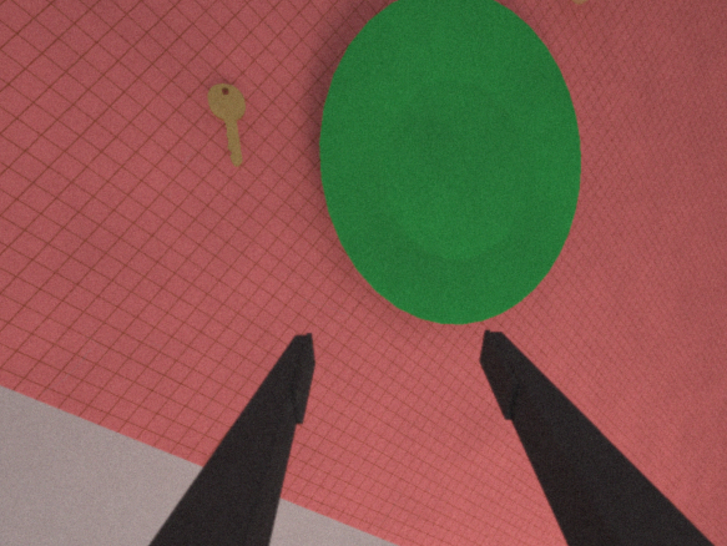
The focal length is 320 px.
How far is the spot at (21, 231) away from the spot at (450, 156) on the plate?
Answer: 27 cm
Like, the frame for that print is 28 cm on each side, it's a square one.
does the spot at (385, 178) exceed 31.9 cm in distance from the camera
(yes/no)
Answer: No
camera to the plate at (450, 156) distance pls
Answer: 26 cm
